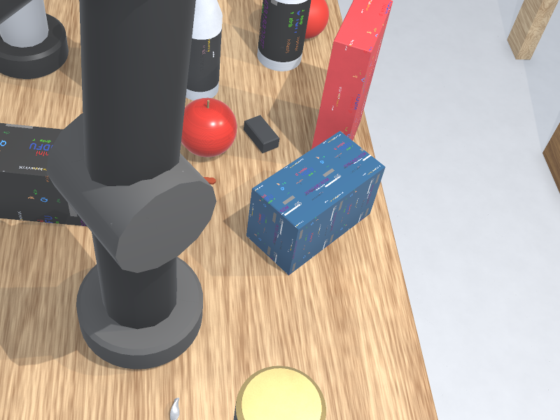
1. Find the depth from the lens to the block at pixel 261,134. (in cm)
83.9
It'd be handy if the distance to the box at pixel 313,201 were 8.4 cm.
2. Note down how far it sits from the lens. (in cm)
70.5
